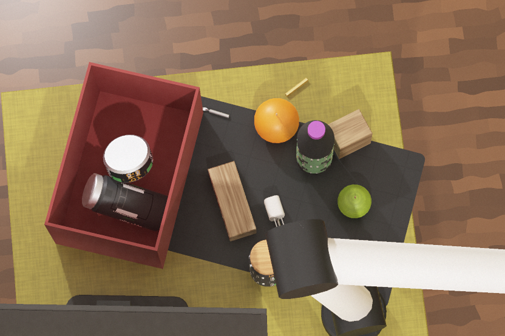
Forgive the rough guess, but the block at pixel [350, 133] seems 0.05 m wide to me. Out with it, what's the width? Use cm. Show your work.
Distance from the camera ~ 335.4 cm
Opposite edges: (334, 140), (367, 124)
Span in pixels = sqrt((367 - 334)**2 + (140 - 124)**2) = 37 px
Focal length ~ 1870 px
Actual span = distance from the camera * span in pixels / focal length = 335.4 * 37 / 1870 = 6.6 cm
